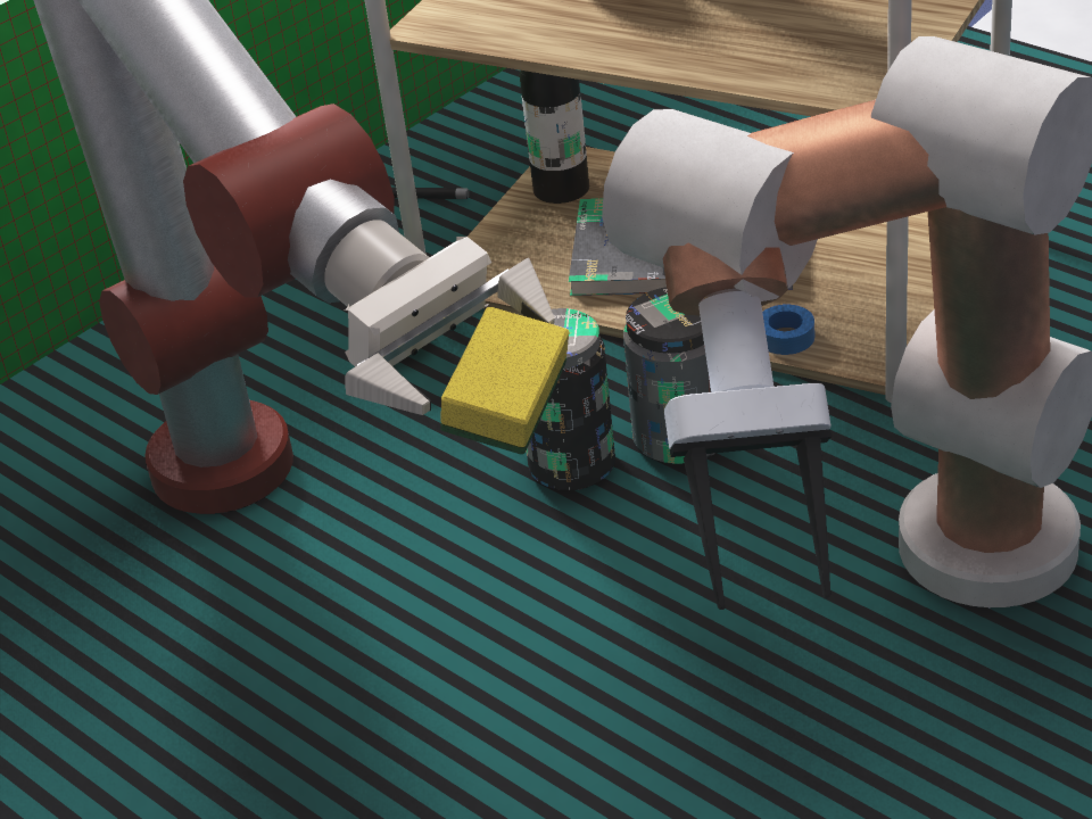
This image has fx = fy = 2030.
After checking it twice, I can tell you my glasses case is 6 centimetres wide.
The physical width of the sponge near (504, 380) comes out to 6 centimetres.
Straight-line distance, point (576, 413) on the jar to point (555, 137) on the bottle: 45 centimetres.
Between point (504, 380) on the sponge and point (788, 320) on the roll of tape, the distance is 69 centimetres.
